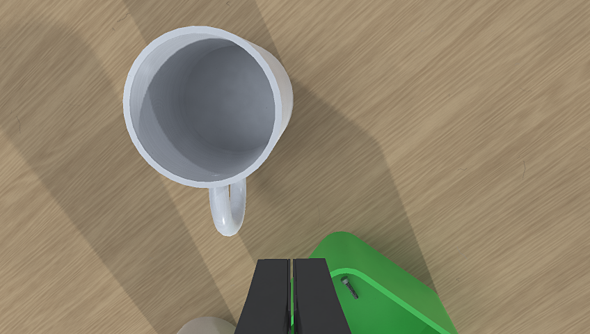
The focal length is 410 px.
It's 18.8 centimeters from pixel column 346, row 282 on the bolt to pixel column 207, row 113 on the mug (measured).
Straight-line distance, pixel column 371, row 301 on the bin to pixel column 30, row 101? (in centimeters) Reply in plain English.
I get 34.6 centimeters.
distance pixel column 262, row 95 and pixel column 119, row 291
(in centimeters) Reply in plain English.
I get 23.1 centimeters.
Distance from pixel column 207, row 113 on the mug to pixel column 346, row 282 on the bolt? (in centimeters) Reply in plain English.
It's 18.8 centimeters.
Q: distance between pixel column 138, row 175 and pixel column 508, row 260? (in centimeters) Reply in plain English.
I get 33.3 centimeters.
